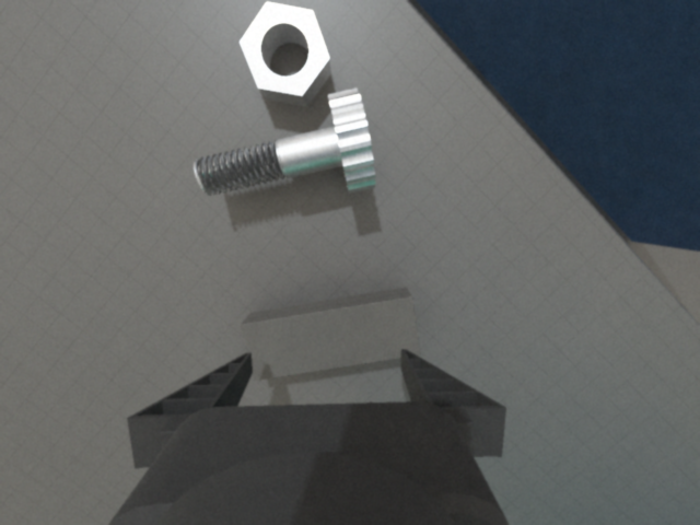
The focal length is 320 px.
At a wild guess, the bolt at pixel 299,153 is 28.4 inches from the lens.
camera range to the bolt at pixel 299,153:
6.1 inches
